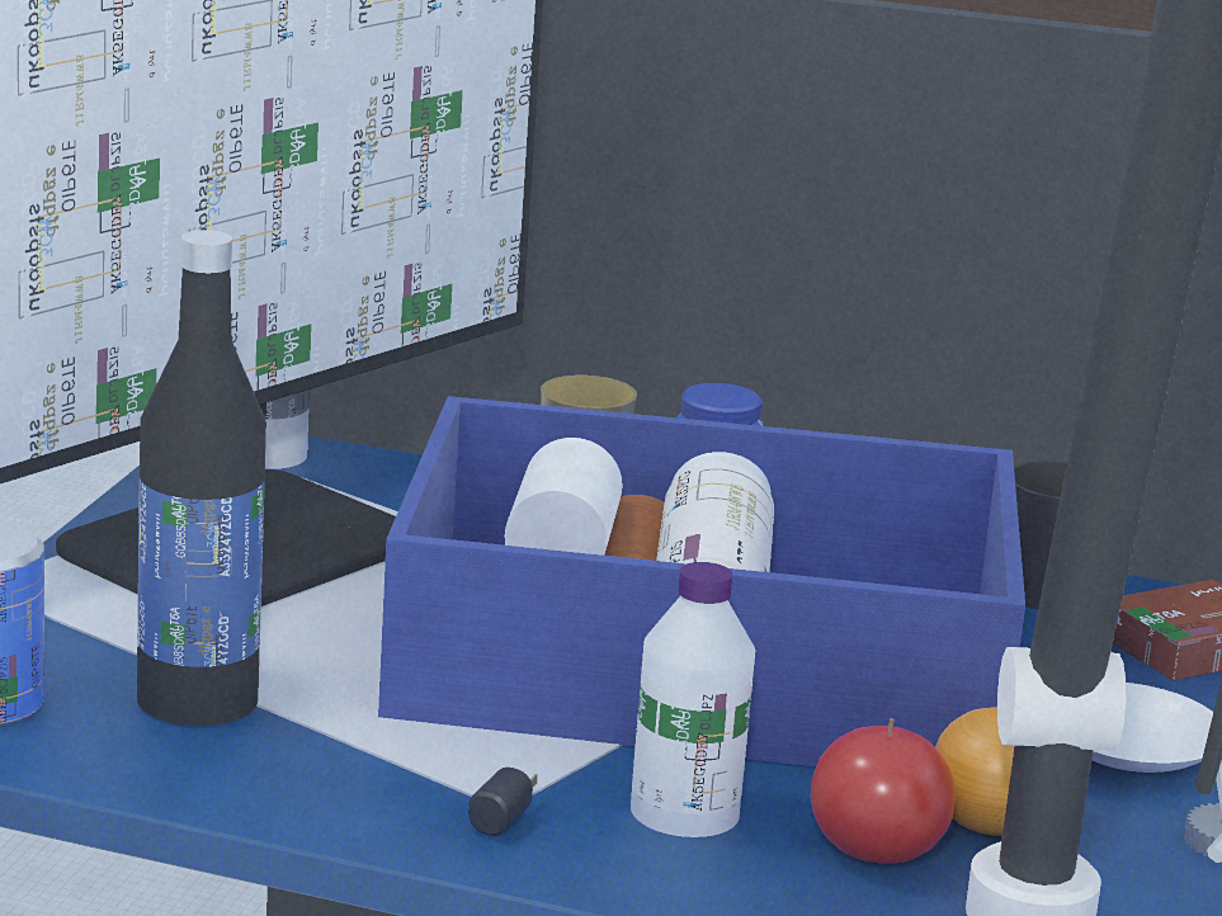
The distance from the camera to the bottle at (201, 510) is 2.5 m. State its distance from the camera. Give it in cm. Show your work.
Depth = 250.0 cm (from the question)
There's nothing to calculate: the depth is 250.0 cm.
